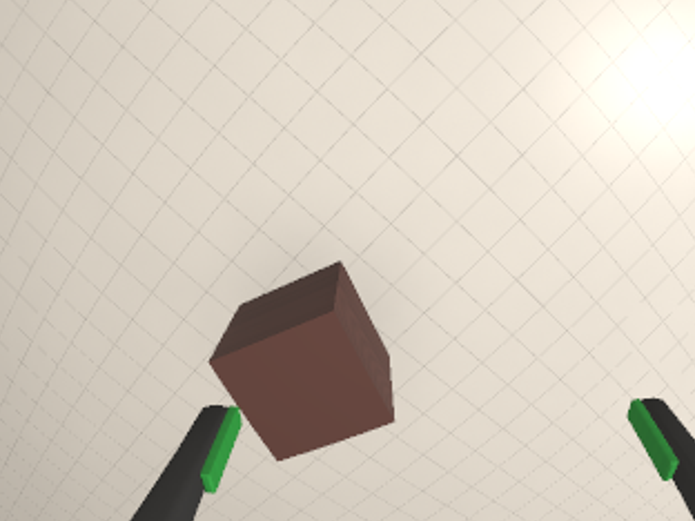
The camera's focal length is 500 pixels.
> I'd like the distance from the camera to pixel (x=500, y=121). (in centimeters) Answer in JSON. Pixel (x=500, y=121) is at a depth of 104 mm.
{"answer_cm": 10.4}
